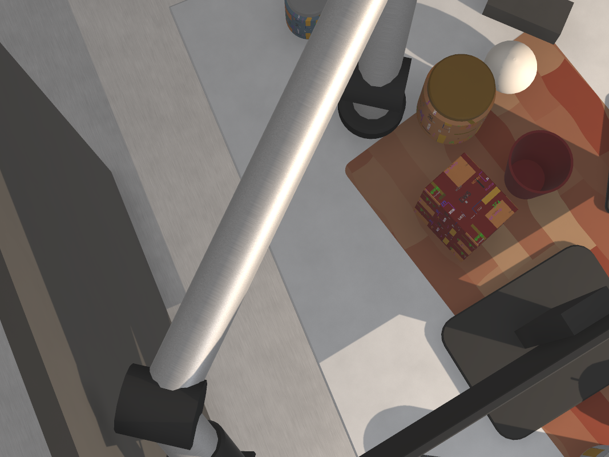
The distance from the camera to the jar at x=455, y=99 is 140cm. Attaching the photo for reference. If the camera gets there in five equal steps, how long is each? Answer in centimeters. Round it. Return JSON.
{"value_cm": 28}
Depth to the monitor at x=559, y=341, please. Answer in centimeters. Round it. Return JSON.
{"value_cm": 125}
